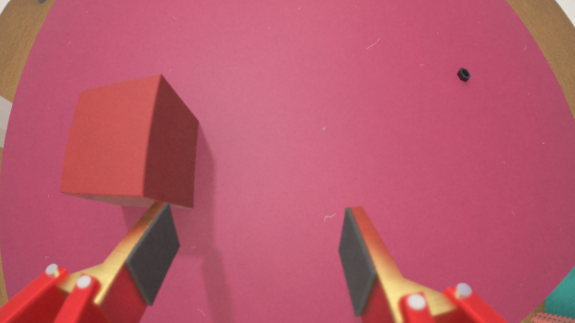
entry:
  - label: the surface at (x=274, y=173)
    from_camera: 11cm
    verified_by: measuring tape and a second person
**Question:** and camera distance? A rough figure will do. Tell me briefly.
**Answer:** Based on your figure, 11cm.

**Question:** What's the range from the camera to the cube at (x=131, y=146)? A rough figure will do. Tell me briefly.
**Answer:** The depth is 7cm.

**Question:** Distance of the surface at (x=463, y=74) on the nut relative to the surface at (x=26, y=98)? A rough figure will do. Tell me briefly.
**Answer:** 35cm

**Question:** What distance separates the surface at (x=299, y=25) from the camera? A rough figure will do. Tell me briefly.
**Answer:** The depth is 13cm.

